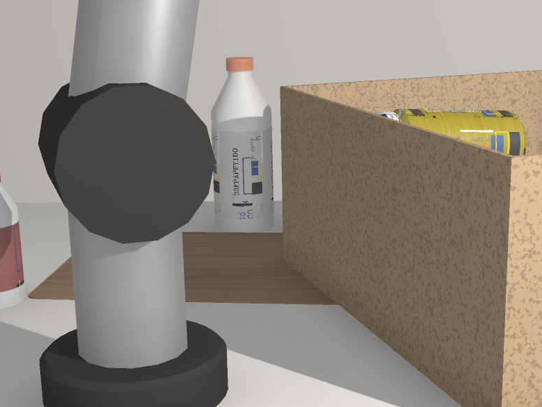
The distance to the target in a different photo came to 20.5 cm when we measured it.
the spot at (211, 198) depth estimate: 374.8 cm
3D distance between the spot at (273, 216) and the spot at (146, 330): 48.9 cm
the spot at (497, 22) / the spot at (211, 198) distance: 127.3 cm
